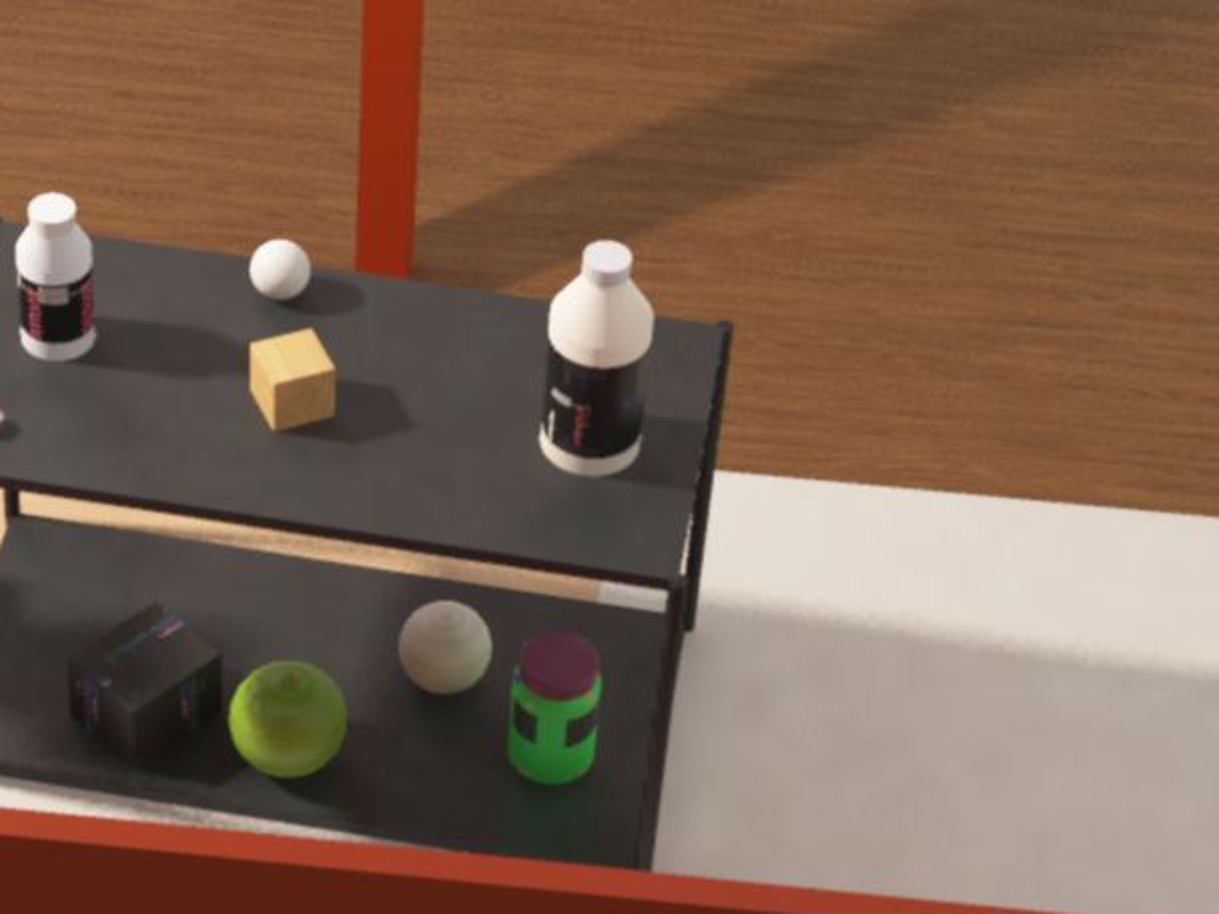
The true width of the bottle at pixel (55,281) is 0.05 metres.
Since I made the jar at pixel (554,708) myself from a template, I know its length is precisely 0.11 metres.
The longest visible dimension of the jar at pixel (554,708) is 0.11 metres.
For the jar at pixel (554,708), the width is 0.06 metres.
